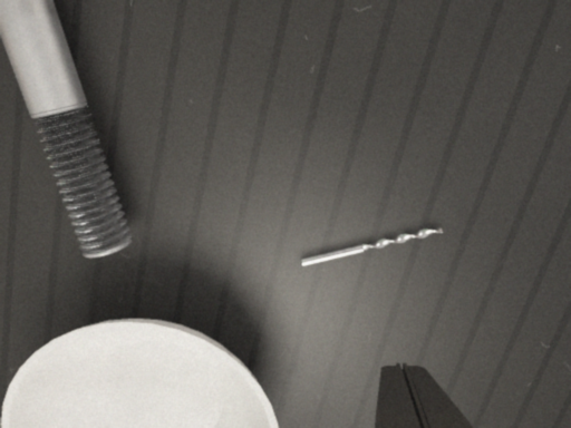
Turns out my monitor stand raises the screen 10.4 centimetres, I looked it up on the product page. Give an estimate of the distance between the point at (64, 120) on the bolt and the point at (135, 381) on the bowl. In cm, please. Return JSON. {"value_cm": 12.2}
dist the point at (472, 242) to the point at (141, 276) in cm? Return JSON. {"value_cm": 14.2}
